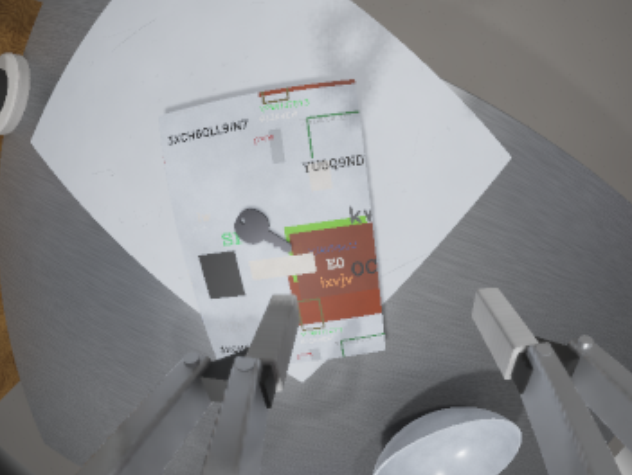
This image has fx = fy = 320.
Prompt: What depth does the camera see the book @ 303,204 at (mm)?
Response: Approximately 230 mm

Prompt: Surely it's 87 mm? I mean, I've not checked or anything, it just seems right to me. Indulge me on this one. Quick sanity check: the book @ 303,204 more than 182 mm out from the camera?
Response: Yes

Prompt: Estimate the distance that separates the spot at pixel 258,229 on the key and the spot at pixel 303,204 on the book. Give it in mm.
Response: Approximately 38 mm

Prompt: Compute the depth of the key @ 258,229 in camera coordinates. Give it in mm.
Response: Approximately 231 mm

